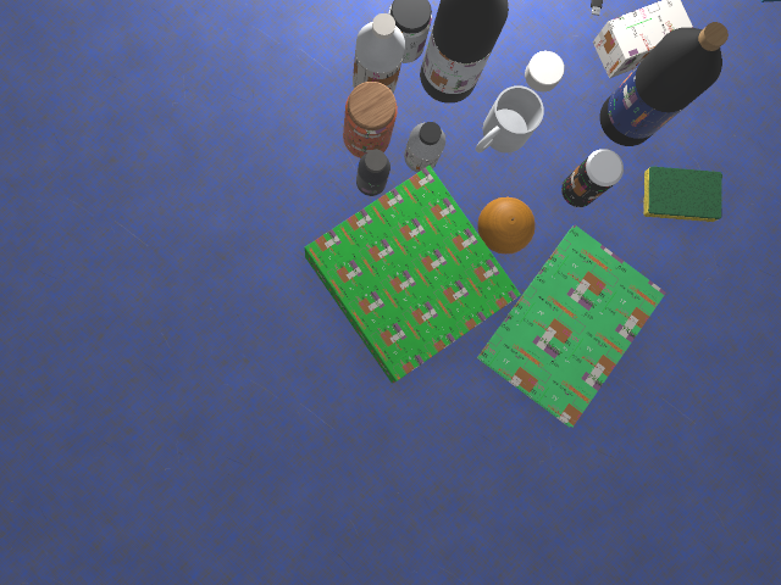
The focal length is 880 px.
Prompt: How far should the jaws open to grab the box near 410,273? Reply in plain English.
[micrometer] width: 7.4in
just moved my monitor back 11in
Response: It's 7.4in, as stated.

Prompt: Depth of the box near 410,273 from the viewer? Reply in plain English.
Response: The depth is 42in.

